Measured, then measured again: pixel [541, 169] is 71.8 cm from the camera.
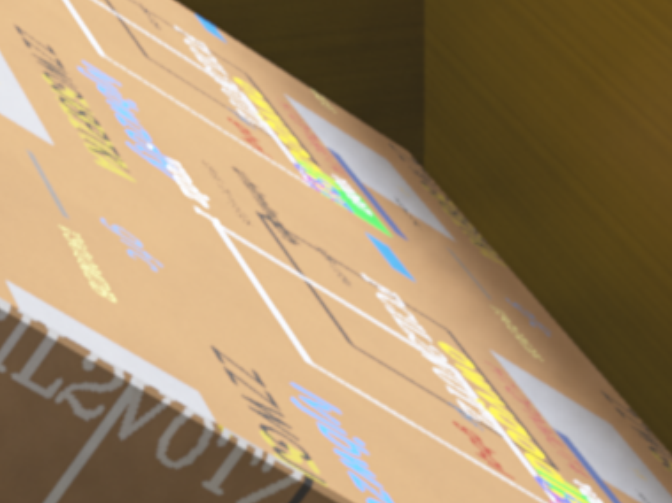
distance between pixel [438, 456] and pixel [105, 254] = 6 cm.
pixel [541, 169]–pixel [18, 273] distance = 33.8 cm.
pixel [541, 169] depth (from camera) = 71.8 cm.
